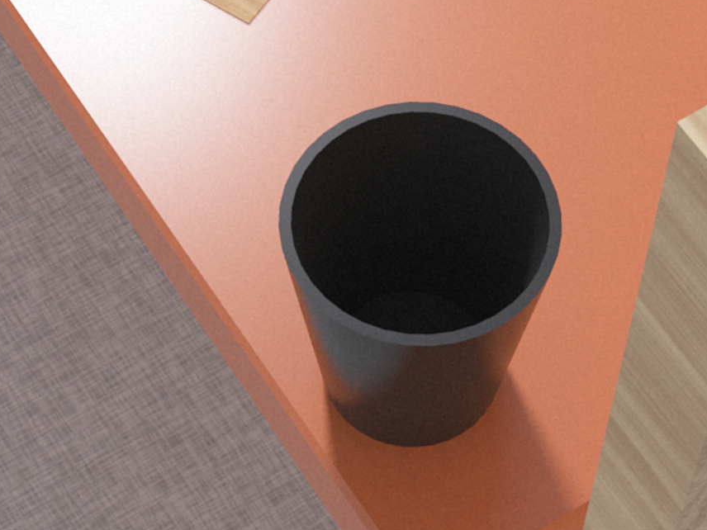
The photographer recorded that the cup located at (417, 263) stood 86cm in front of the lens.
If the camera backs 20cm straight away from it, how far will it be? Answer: That would be 106cm.
